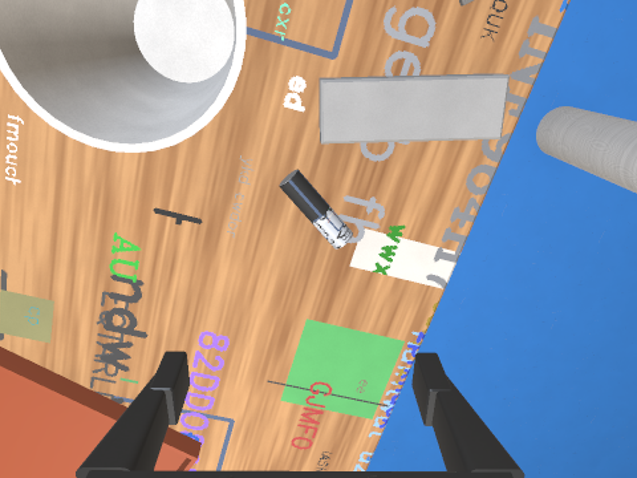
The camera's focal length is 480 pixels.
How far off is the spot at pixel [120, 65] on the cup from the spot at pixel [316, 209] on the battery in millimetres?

Just about 120 mm.

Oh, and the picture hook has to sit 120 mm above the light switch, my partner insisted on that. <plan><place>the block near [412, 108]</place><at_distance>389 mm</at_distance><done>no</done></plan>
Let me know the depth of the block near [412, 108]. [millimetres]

Close to 245 mm.

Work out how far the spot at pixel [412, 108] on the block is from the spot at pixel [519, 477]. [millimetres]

About 178 mm.

